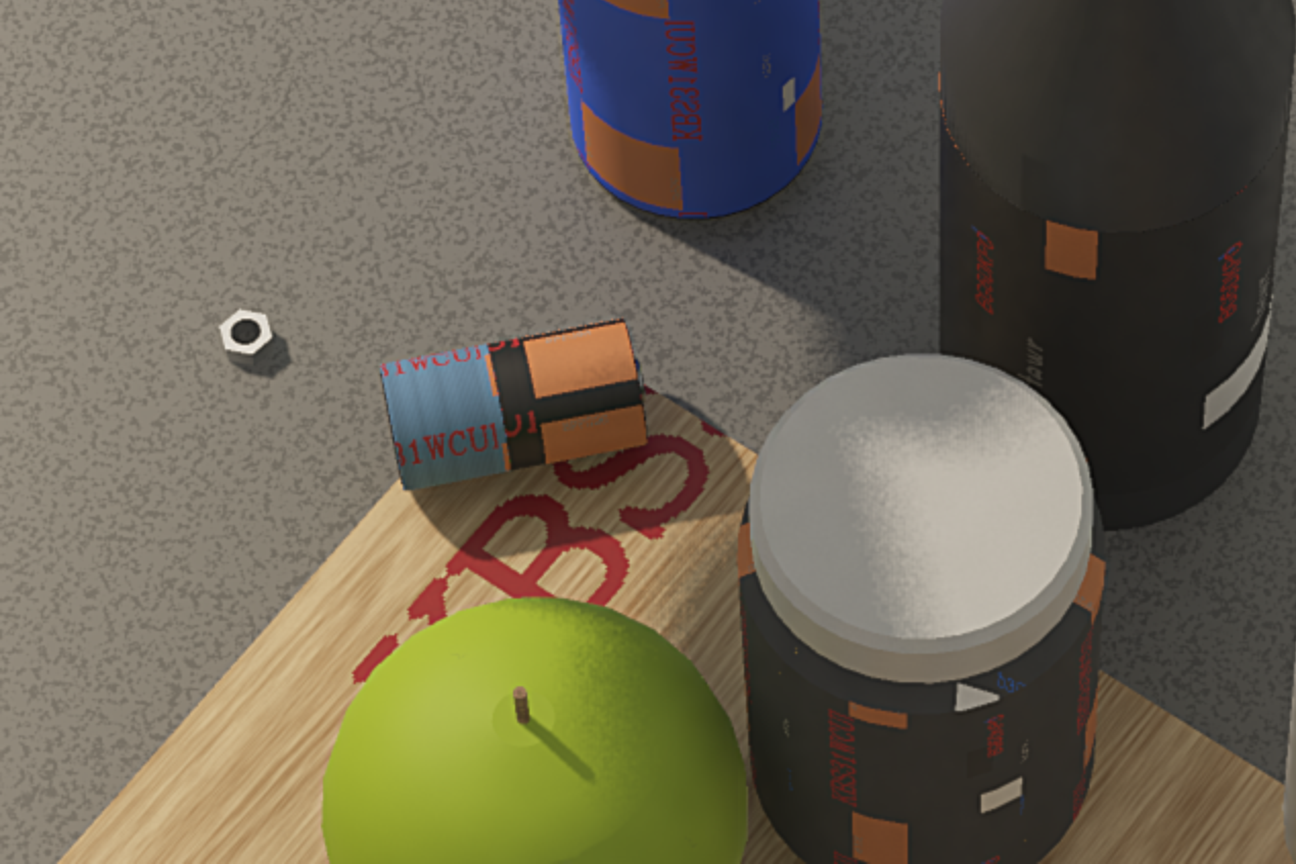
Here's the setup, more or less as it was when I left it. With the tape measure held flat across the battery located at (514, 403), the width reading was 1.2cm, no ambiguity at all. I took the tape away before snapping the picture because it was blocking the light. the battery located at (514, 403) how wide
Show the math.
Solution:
Real size = 1.2 cm (your figure)
There's nothing to calculate: the width is 1.2 cm.
